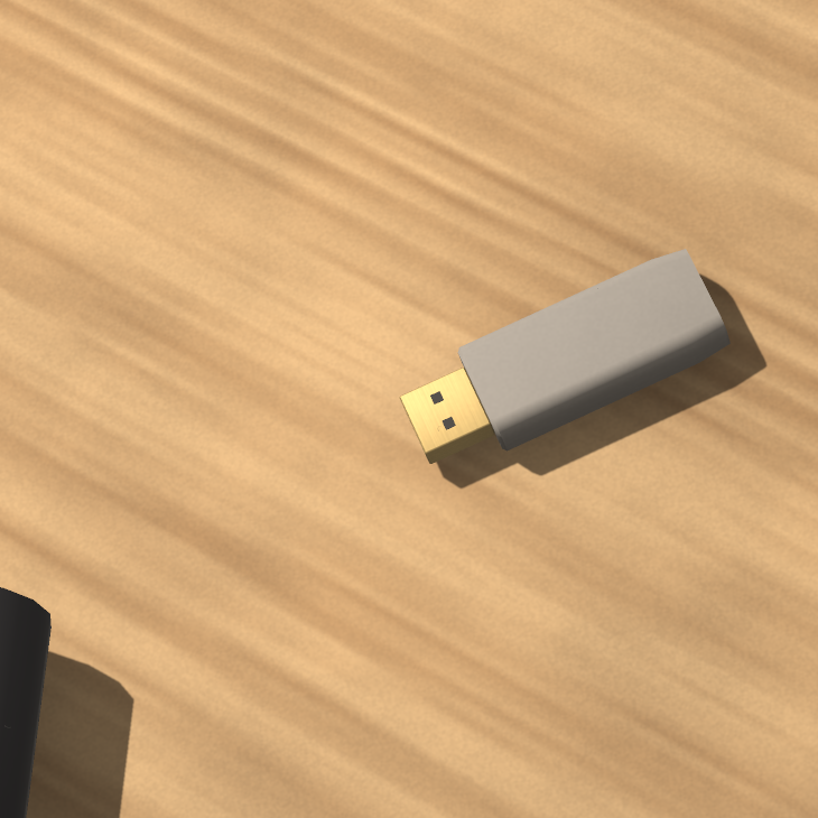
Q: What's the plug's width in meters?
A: 0.019
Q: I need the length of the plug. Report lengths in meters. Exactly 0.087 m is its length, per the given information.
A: 0.087
